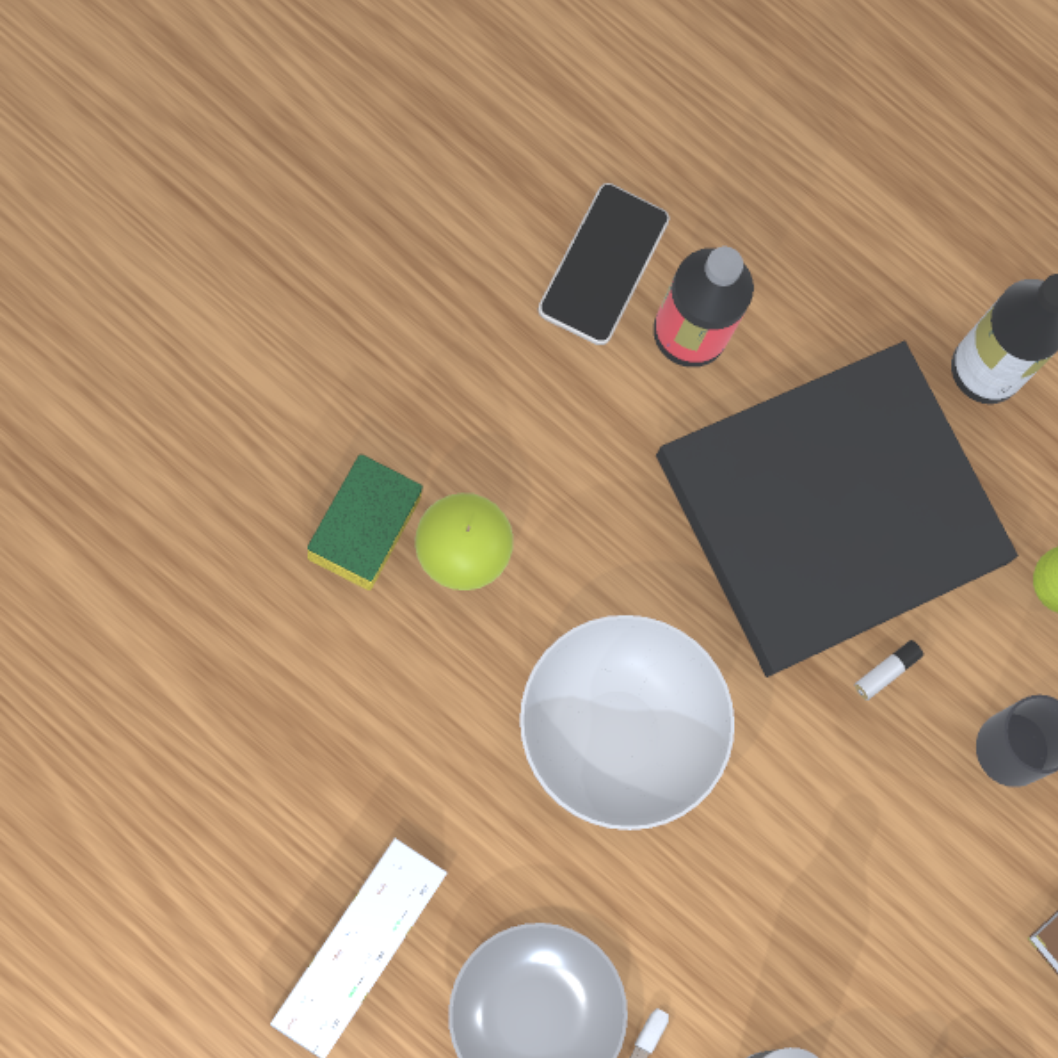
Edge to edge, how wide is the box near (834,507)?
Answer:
0.25 m
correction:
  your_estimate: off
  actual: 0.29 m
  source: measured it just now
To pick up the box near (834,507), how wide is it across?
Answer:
0.29 m
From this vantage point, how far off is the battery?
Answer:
2.2 m
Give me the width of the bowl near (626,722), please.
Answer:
0.2 m
